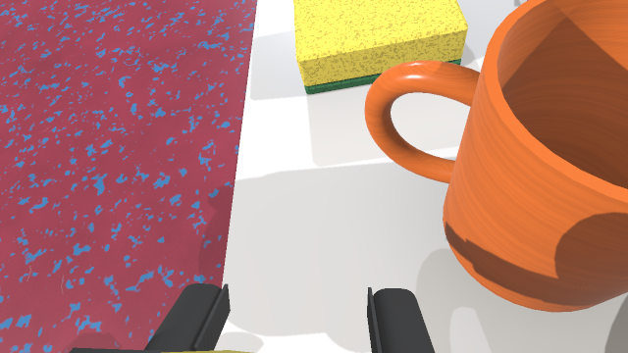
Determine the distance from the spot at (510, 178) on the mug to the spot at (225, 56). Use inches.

8.4 inches

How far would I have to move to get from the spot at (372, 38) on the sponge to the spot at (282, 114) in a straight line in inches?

2.6 inches

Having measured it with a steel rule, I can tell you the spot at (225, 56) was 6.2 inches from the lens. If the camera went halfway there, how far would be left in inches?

3.1 inches

